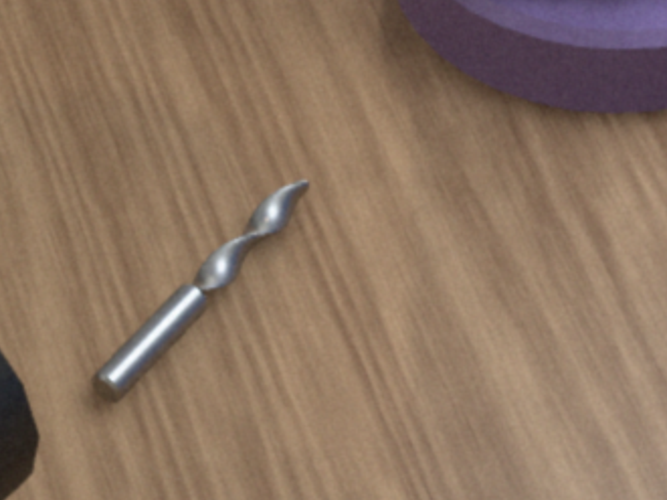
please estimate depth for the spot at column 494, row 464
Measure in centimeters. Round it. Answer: roughly 100 cm
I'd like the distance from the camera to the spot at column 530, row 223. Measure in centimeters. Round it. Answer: roughly 106 cm
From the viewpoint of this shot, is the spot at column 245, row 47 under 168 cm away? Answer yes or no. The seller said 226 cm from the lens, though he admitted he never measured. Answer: yes
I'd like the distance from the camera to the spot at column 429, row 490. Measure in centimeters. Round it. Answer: roughly 99 cm
